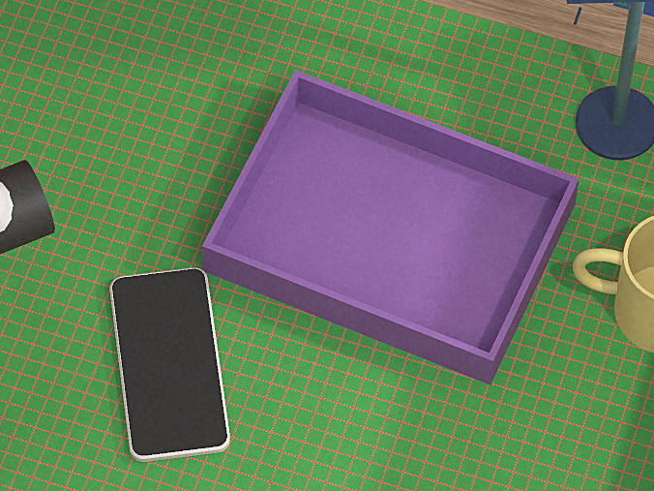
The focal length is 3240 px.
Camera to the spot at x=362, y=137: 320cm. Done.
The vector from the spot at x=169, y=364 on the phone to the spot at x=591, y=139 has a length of 48cm.
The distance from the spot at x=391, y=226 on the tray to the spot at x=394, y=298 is 8cm.
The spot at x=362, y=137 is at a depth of 320cm.
